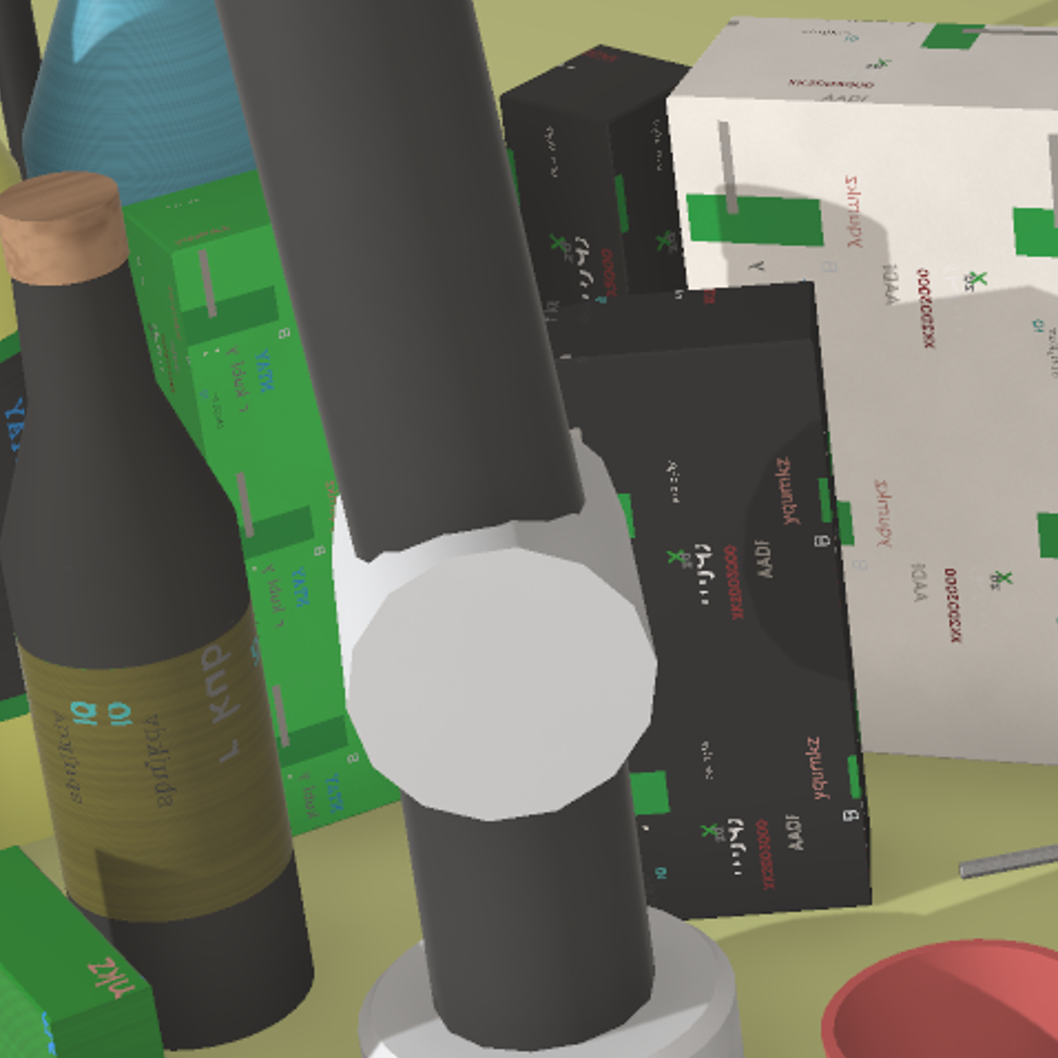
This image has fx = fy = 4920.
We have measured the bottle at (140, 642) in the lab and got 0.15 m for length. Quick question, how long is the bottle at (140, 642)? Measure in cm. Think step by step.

Actual size = 15.0 cm (your figure)
No estimate is needed, so the answer is 15.0 cm.
